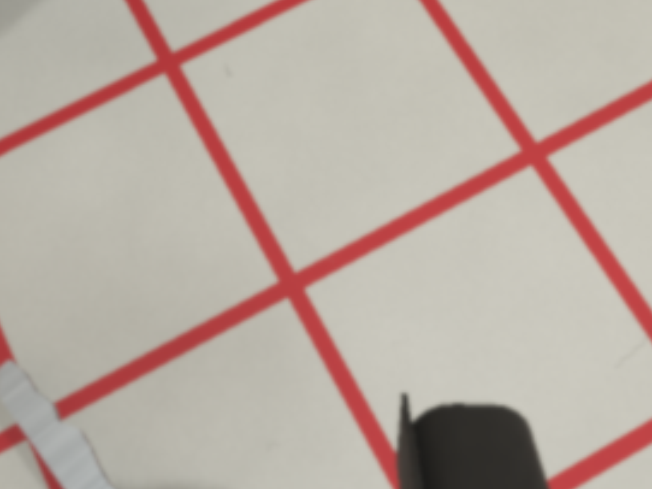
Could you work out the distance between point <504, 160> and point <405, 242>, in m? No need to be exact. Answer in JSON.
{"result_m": 0.02}

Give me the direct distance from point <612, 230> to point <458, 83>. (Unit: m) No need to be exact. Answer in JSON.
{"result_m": 0.03}

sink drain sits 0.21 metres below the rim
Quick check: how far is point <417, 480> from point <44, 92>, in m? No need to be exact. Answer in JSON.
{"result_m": 0.09}

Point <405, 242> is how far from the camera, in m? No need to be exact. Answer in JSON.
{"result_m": 0.14}

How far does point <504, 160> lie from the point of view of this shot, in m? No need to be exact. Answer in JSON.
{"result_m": 0.15}

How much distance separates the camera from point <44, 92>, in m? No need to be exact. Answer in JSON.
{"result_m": 0.15}

